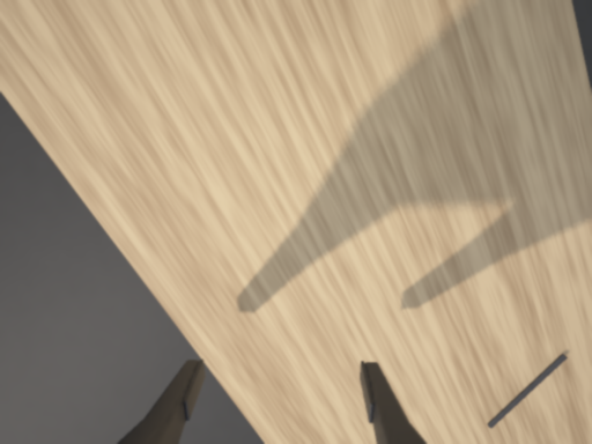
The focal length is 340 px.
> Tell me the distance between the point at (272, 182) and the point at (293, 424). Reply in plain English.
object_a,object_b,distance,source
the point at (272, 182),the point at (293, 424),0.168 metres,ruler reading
The 3D distance between the point at (272, 182) and the point at (293, 424) comes to 0.168 metres.
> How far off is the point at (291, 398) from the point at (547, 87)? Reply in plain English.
The vector from the point at (547, 87) to the point at (291, 398) has a length of 0.225 metres.
